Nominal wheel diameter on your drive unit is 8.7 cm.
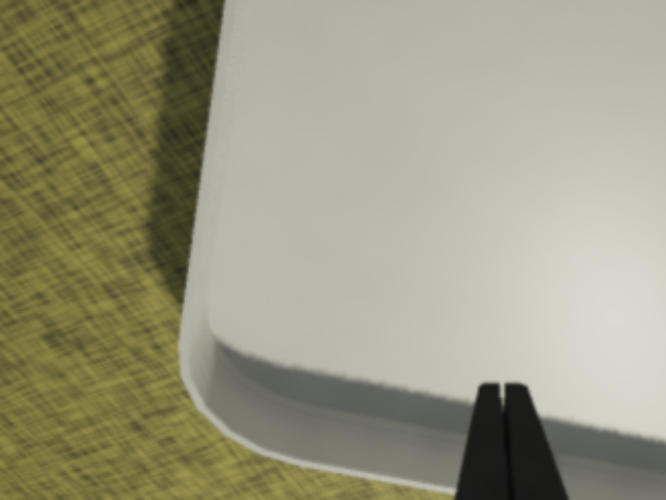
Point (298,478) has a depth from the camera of 37.9 cm.
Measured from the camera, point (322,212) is 28.9 cm away.
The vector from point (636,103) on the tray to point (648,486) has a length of 16.8 cm.
